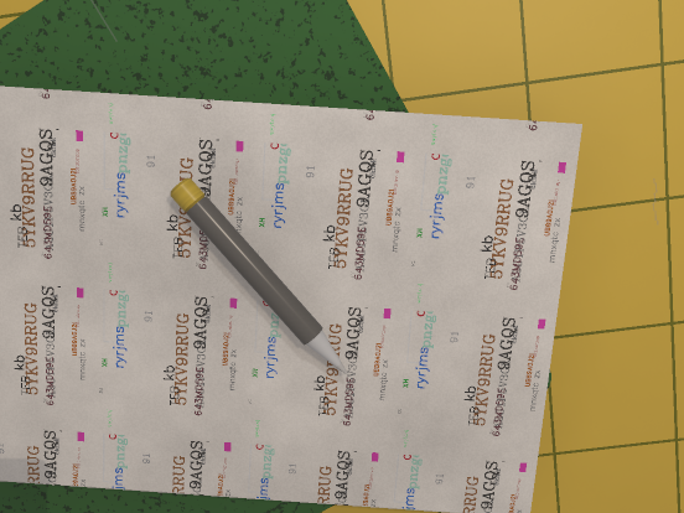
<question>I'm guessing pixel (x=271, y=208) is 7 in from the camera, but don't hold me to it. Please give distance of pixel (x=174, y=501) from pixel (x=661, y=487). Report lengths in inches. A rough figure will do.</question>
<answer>~9 in.</answer>
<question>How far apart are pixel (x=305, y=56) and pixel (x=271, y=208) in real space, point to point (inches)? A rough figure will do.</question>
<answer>~3 in.</answer>
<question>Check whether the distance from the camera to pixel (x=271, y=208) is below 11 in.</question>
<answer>Yes.</answer>
